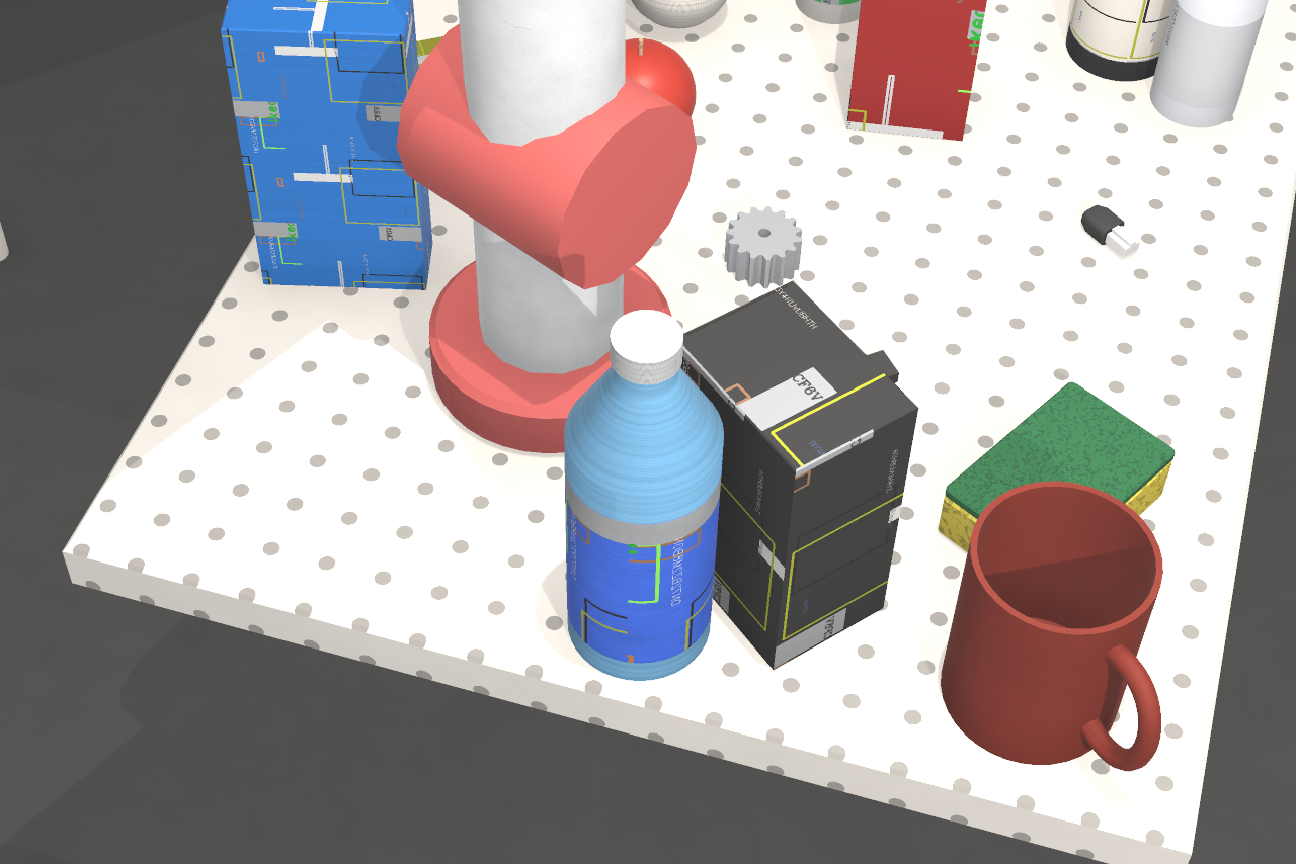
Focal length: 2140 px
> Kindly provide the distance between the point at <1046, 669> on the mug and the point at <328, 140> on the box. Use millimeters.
~447 mm
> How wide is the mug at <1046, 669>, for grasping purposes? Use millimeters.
~87 mm
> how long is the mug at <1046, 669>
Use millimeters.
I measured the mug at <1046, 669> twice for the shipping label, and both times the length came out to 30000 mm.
30000 mm can't be right. It looks like about 131 mm.
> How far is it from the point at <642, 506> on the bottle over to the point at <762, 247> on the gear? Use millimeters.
~296 mm
